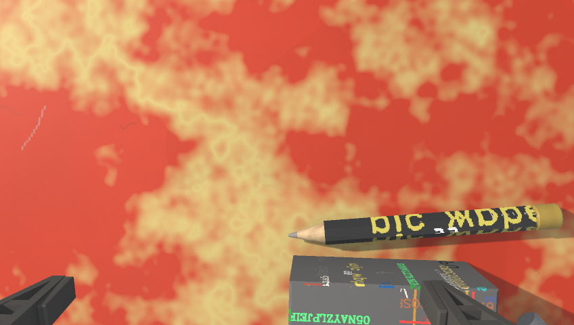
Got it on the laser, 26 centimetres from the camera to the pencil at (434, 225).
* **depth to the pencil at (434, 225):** 26 centimetres
